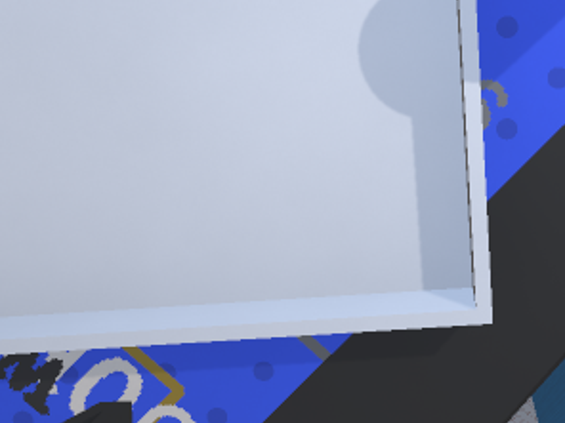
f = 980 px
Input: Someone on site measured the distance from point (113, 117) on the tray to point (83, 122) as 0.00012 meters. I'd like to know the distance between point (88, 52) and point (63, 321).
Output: 0.072 meters
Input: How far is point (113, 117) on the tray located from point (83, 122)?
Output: That 0.00012 meters doesn't fit this picture. I'd estimate 0.008 meters.
